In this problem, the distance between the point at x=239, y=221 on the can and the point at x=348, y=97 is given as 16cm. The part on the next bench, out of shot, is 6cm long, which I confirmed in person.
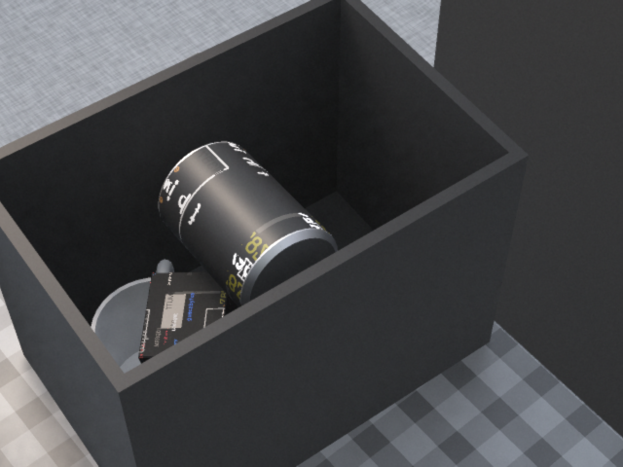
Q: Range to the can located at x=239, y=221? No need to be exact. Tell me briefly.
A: 57cm from the camera.
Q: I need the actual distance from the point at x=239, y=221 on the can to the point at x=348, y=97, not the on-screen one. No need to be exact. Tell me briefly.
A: Straight line: 16cm.
